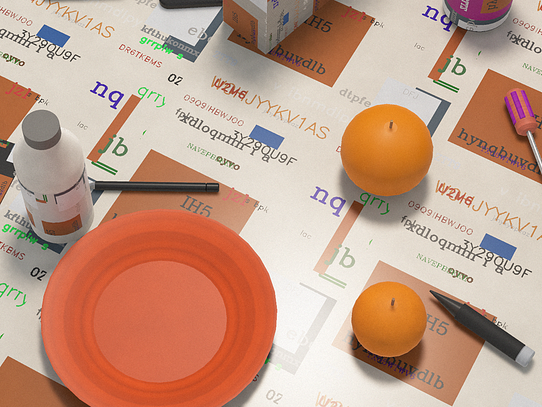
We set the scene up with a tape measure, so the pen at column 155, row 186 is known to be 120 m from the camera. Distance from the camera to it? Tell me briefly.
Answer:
It looks closer to 122.7 cm, so I'd double-check that 120 m.
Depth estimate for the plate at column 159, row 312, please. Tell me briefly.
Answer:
The camera is 117.1 cm from the plate at column 159, row 312.
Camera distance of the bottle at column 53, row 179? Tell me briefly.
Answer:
The bottle at column 53, row 179 sits about 111.5 cm away.
